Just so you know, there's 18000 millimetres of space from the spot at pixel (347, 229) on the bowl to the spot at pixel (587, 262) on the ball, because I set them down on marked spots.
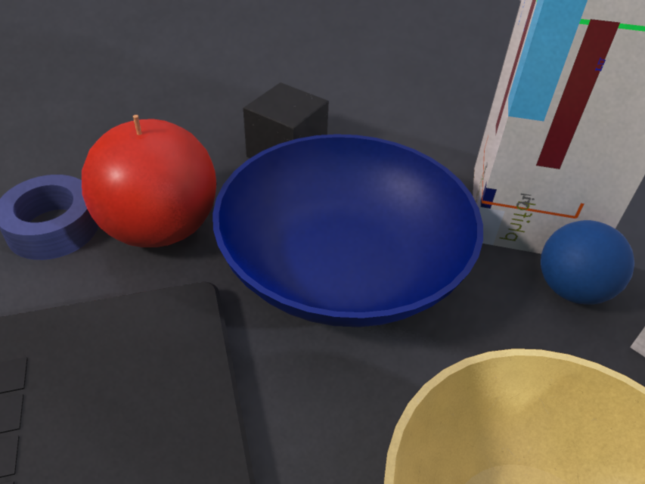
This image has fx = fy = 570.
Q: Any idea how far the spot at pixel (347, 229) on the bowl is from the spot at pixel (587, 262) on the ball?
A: About 126 millimetres, going by the photo. Is 18000 millimetres a typo?
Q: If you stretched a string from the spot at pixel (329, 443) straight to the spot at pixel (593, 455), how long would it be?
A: It comes to 105 millimetres.
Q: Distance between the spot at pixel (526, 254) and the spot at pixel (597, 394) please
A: It comes to 116 millimetres.
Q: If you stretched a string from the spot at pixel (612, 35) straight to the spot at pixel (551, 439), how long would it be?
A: Roughly 167 millimetres.
